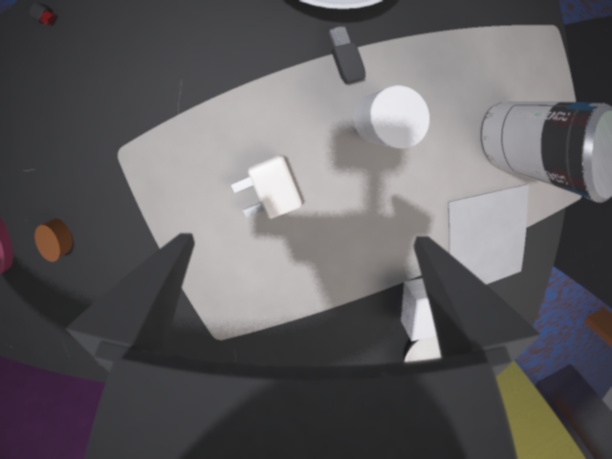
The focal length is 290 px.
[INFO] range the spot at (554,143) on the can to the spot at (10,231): 540mm
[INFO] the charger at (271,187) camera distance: 210mm
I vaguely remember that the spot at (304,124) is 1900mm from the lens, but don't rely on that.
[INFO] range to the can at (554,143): 133mm
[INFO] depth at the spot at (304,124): 213mm
